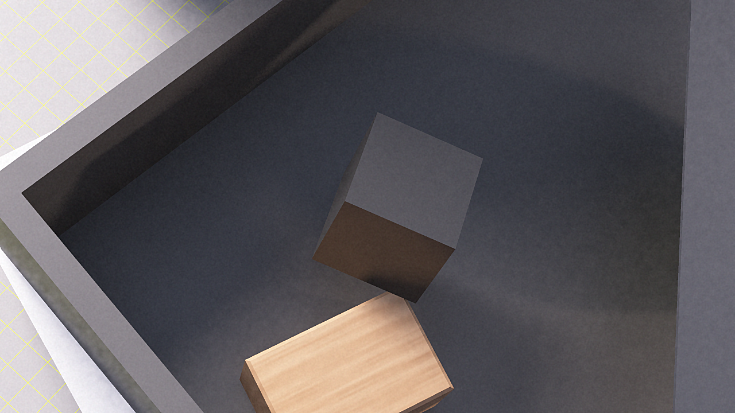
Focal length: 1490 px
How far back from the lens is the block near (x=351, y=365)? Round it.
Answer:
Roughly 49 centimeters from the viewpoint.
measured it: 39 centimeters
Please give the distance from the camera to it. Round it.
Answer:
It's 39 centimeters away.
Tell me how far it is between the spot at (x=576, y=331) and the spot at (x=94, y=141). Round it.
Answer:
I get 15 centimeters.
